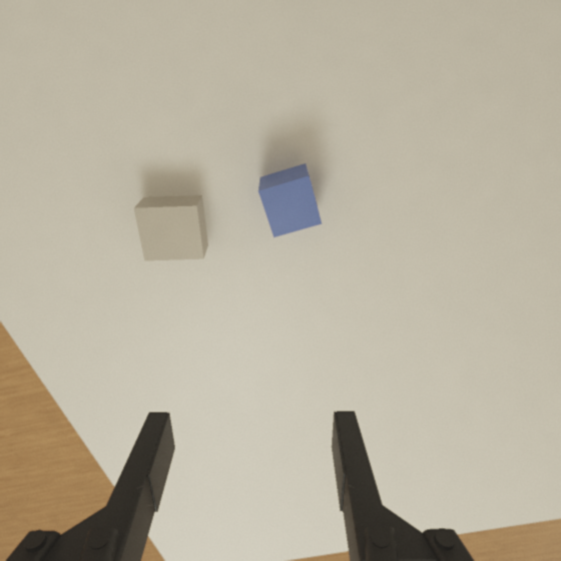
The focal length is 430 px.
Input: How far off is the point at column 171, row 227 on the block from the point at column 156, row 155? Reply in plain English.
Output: From the point at column 171, row 227 on the block to the point at column 156, row 155 it is 2.5 in.
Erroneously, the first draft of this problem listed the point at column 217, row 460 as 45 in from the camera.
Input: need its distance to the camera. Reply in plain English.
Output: The camera sees the point at column 217, row 460 at a depth of 21.6 in.
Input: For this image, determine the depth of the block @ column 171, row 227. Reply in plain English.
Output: The depth of the block @ column 171, row 227 is 14.4 in.
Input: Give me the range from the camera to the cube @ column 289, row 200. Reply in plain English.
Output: The distance between the lens and the cube @ column 289, row 200 is 13.5 in.
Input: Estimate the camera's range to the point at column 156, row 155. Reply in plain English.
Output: Seen from the camera, the point at column 156, row 155 lies at a depth of 14.4 in.
